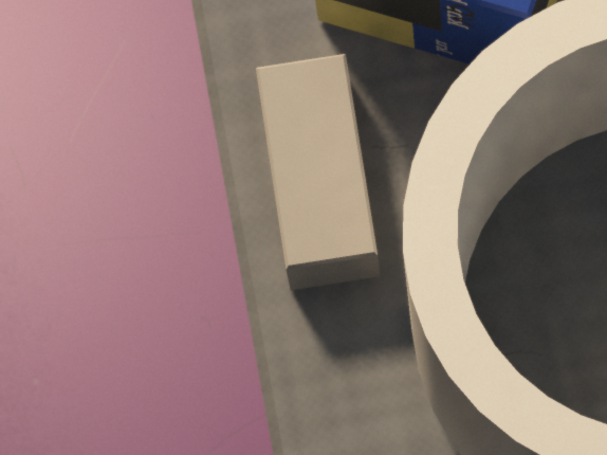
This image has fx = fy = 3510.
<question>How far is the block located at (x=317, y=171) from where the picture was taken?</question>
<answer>Approximately 665mm.</answer>
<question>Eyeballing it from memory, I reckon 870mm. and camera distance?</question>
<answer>The block located at (x=317, y=171) sits about 665mm away.</answer>
